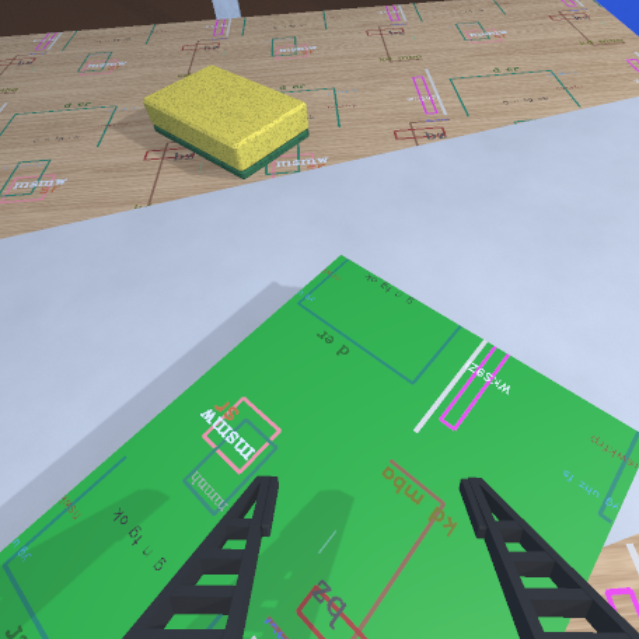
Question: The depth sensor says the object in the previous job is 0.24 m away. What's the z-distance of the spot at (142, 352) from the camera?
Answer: 0.214 m

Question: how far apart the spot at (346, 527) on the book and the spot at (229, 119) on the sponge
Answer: 0.28 m

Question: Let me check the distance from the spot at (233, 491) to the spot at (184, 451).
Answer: 0.025 m

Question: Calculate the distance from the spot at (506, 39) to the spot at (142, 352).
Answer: 0.454 m

